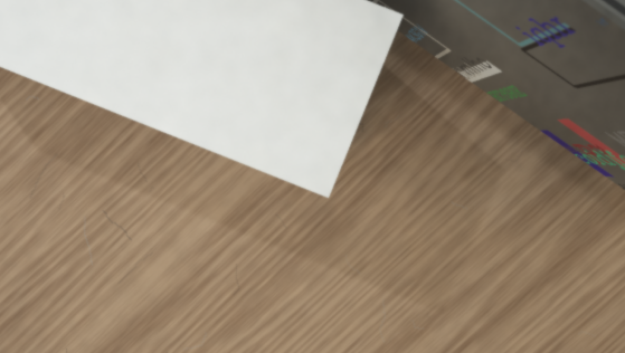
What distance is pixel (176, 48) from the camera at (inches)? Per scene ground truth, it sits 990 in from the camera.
It looks closer to 6.1 in, so I'd double-check that 990 in.
